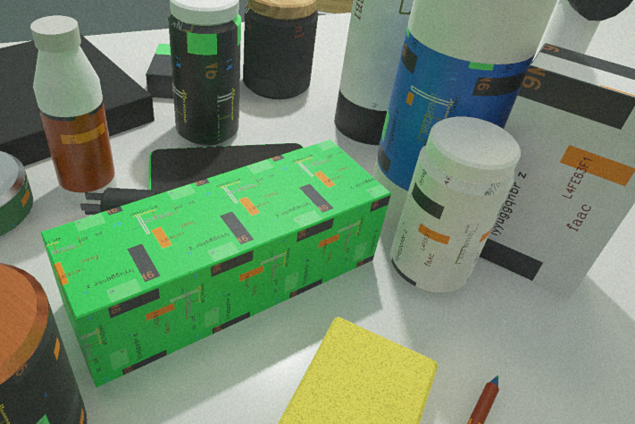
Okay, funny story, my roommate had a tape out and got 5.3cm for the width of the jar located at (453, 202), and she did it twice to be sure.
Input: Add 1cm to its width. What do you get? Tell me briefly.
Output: That would be 6.3cm.
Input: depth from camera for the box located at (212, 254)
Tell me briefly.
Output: The depth is 28.7cm.
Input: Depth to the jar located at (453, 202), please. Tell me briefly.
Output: 30.4cm.
